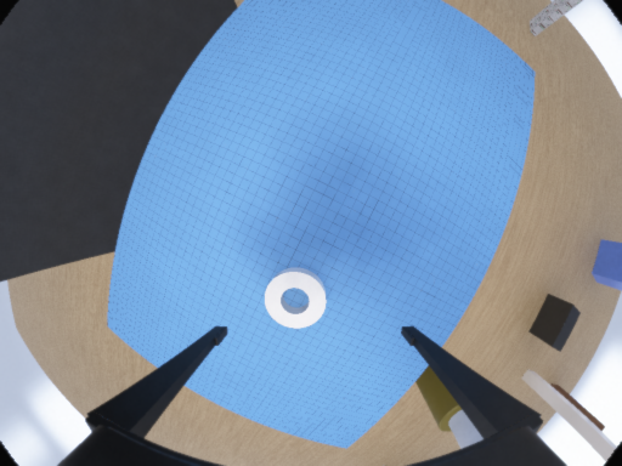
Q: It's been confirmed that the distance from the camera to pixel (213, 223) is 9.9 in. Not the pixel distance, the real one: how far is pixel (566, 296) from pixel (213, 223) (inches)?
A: 97 in.
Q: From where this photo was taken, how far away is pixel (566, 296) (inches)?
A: 40.9 in.
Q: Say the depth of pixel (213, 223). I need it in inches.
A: 9.9 in.
